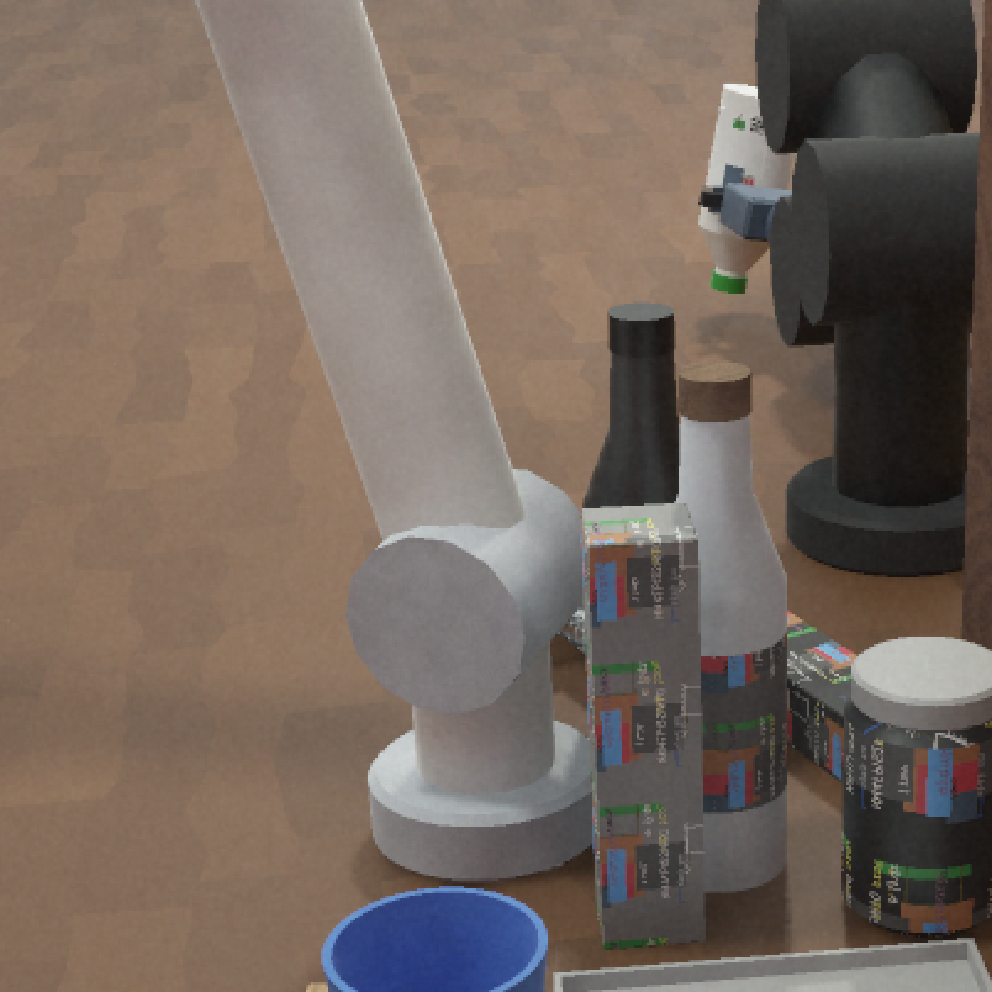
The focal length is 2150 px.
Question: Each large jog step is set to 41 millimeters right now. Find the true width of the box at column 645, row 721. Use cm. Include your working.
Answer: Distance: about 86.9 cm
Opposite edges: (591, 728), (699, 724)
Size in the image = sqrt((699 - 591)^2 + (728 - 724)^2) = 108 px
Actual size = distance * size in the image / focal length = 86.9 * 108 / 2150 = 4.4 cm
